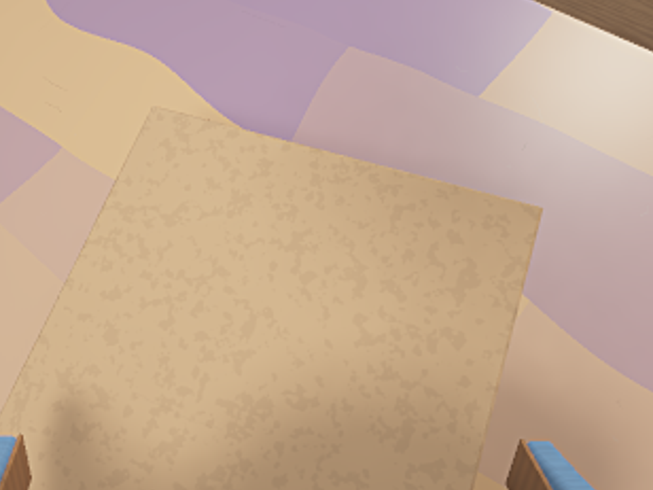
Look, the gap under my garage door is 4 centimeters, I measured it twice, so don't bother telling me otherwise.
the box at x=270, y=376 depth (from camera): 14 centimeters
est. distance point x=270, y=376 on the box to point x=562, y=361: 8 centimeters
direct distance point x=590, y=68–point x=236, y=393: 15 centimeters
